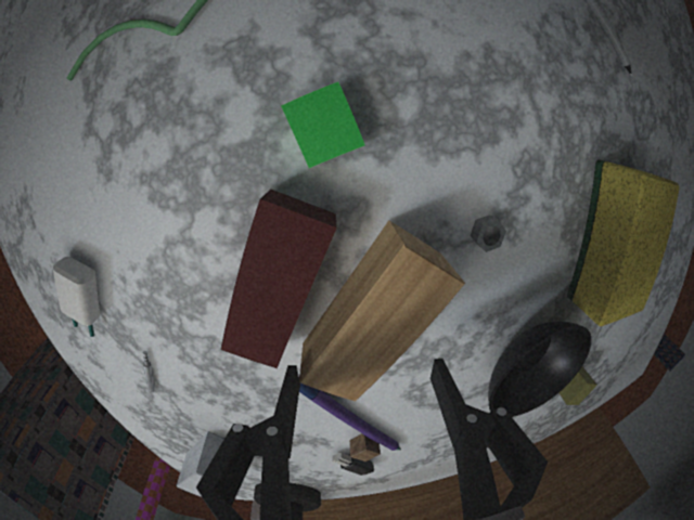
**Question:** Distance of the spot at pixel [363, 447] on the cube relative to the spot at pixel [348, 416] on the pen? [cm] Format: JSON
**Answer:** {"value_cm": 4.4}

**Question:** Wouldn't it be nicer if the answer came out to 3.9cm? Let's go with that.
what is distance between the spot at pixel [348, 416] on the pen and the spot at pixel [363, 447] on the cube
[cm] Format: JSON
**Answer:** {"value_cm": 4.4}

